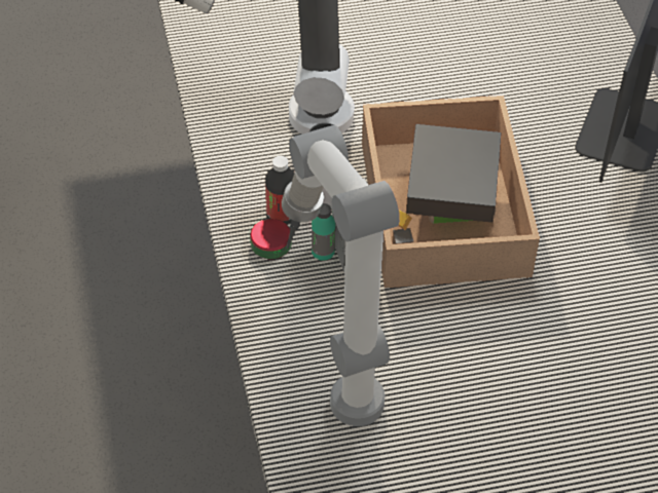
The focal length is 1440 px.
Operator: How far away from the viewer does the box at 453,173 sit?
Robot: 2.9 metres
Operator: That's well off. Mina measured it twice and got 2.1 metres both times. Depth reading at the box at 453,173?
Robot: 2.1 metres
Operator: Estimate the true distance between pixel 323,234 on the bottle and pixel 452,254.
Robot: 0.19 metres
